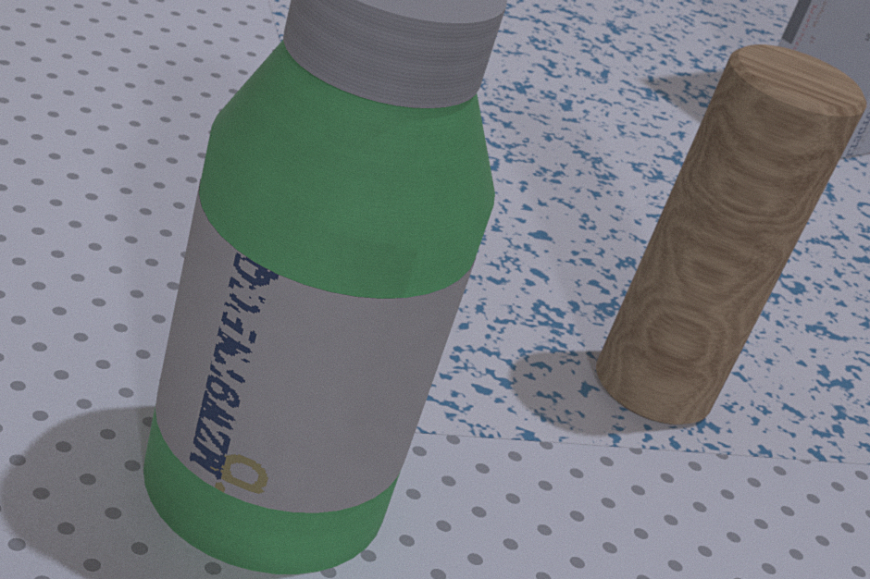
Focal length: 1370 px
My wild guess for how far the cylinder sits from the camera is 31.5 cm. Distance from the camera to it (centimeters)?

26.6

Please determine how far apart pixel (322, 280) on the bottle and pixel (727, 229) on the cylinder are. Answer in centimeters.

10.4

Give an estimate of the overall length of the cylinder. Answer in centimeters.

8.1

